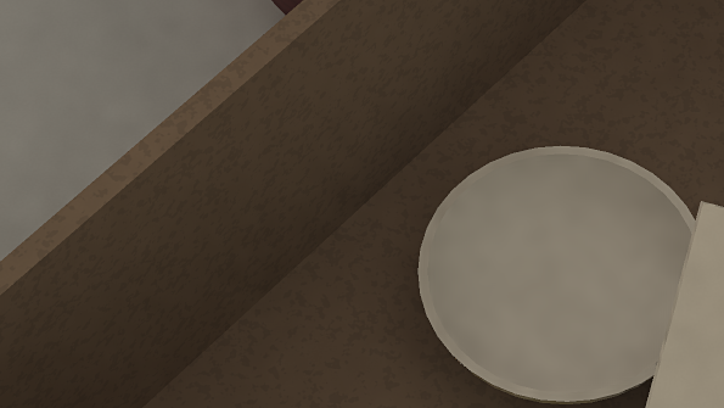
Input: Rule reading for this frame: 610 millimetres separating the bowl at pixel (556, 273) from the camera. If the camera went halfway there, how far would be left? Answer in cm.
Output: 30.5 cm
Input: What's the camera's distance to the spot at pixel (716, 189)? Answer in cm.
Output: ~62.4 cm
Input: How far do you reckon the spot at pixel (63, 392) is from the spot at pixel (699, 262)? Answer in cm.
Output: ~14.8 cm
